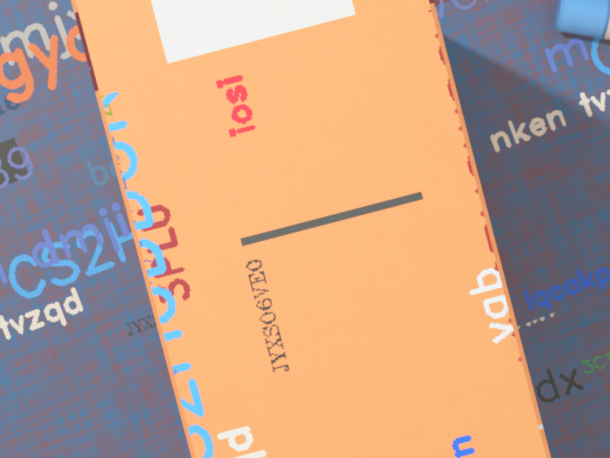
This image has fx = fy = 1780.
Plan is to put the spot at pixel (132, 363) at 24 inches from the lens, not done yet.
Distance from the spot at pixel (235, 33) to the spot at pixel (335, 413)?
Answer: around 2.6 inches
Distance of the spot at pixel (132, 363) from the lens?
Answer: around 20.4 inches
